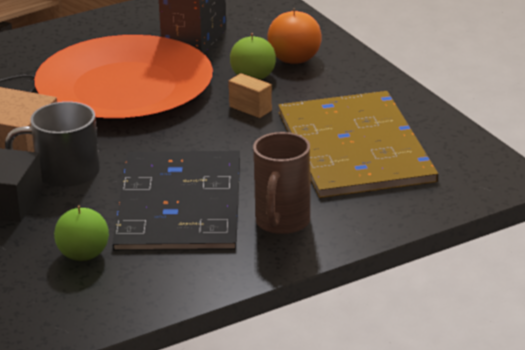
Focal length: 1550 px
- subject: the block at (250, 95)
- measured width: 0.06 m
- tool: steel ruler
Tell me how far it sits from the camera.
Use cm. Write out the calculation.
Actual size ≈ 6.0 cm, as given
Endpoints: (229, 88), (271, 103)
Apparent size = sqrt((271 - 229)^2 + (103 - 88)^2) = 45 px
Depth = focal length * actual size / apparent size = 1550 * 6.0 / 45 = 206.7 cm
